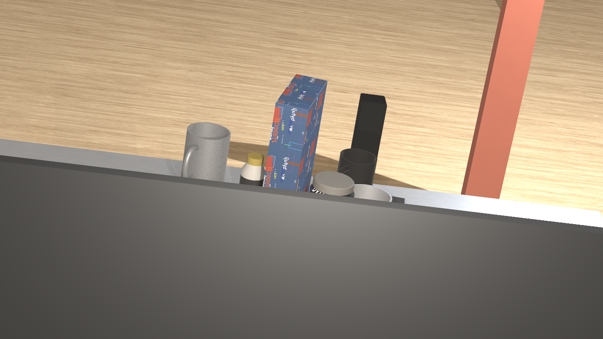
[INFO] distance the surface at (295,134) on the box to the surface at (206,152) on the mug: 20 cm
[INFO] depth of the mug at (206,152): 264 cm
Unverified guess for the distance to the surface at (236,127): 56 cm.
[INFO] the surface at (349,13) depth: 594 cm
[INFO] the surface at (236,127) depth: 468 cm
